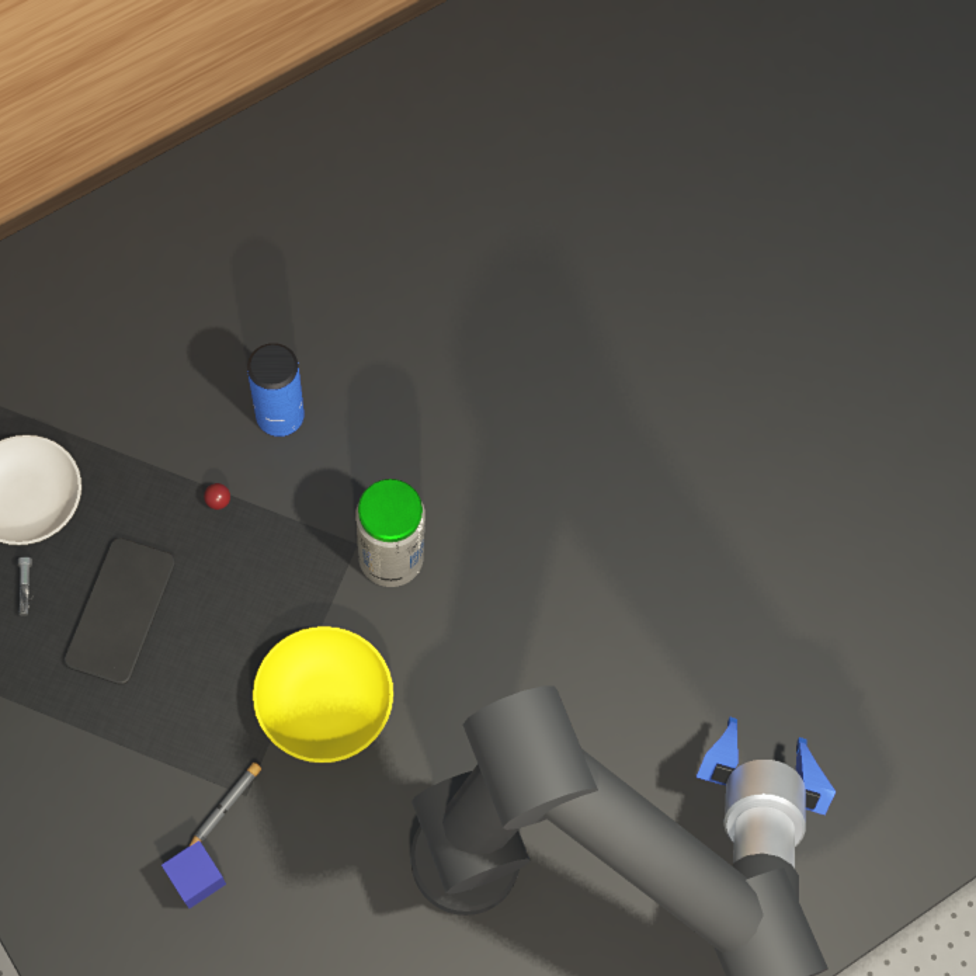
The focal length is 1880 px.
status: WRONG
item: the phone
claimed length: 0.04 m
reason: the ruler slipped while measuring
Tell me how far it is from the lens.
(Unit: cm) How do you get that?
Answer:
Real size ~ 15.0 cm
Edge pixels: (94, 676), (145, 545)
Size in the image = sqrt((145 - 94)**2 + (676 - 545)**2) = 141 px
Depth = focal length * real size / size in the image = 1880 * 15.0 / 141 = 200.0 cm
